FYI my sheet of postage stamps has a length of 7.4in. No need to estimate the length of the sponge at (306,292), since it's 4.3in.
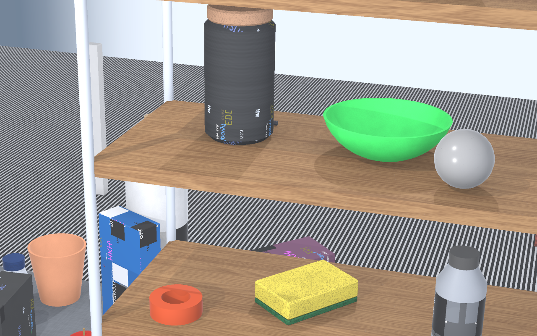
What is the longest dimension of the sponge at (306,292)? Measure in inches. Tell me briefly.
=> The longest visible dimension of the sponge at (306,292) is 4.3in.
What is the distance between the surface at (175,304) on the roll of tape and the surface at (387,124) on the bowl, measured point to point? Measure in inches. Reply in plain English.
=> Straight-line distance, the surface at (175,304) on the roll of tape to the surface at (387,124) on the bowl: 11.9in.
